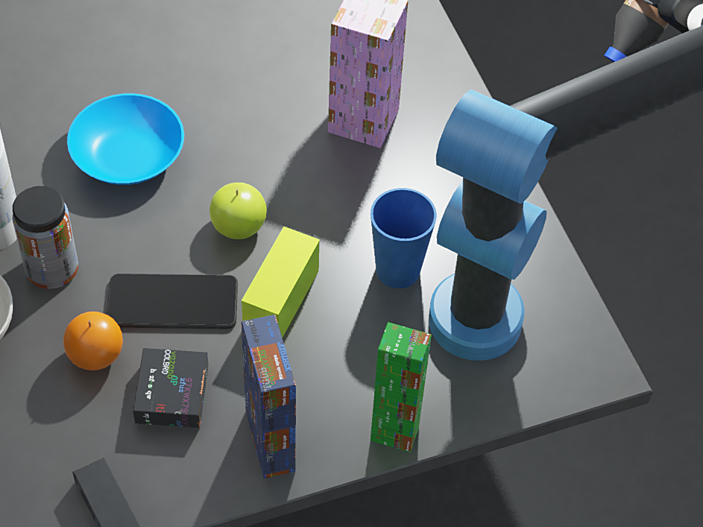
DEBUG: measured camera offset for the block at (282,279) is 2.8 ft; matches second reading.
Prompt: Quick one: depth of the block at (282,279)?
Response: 2.8 ft, as you mentioned.

